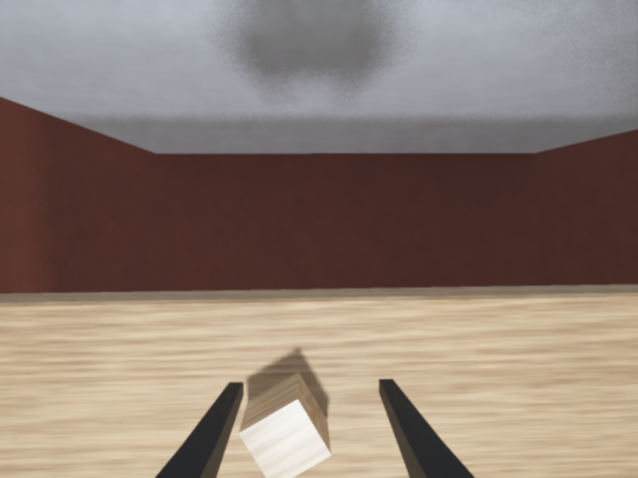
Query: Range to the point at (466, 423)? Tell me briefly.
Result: 253 mm or so.
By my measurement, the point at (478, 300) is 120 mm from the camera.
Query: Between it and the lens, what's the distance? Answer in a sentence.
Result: That's 120 mm.
